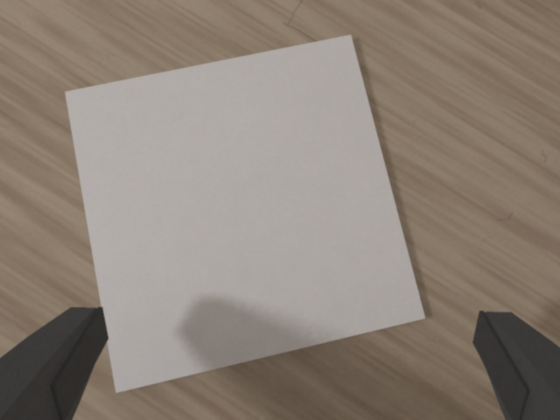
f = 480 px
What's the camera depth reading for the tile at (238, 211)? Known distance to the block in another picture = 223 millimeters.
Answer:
143 millimeters
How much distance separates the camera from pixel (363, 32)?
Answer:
154 millimeters
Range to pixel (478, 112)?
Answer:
151 millimeters
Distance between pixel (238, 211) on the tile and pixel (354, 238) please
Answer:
36 millimeters
